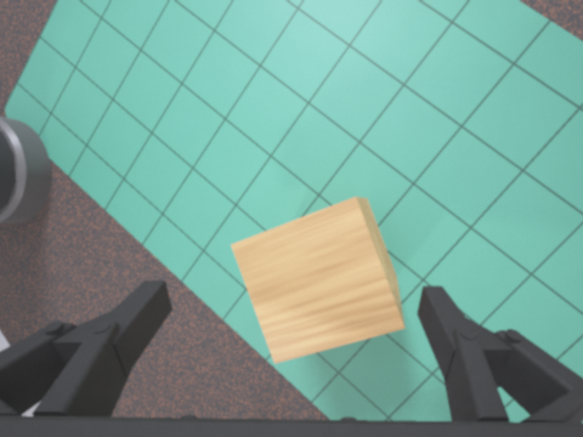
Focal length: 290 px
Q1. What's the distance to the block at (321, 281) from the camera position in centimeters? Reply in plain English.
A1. Its depth is about 11.7 centimeters.

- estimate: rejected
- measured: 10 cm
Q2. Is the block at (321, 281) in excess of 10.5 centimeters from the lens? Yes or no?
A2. No

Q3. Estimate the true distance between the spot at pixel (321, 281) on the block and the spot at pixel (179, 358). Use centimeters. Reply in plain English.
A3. I get 15.4 centimeters.

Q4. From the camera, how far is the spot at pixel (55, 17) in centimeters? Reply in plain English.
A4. That's 21.9 centimeters.

